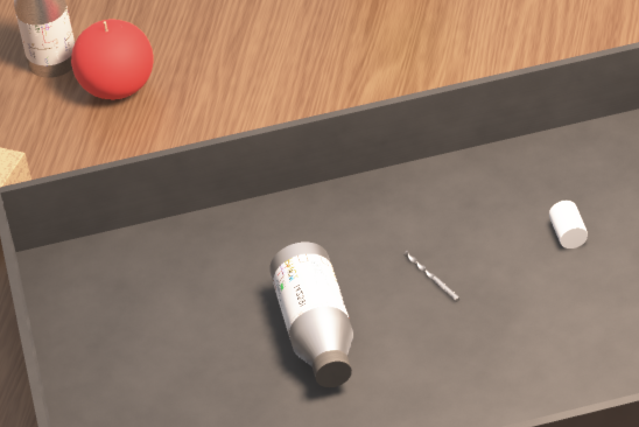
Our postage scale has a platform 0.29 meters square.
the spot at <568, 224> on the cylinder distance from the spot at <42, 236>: 0.46 meters
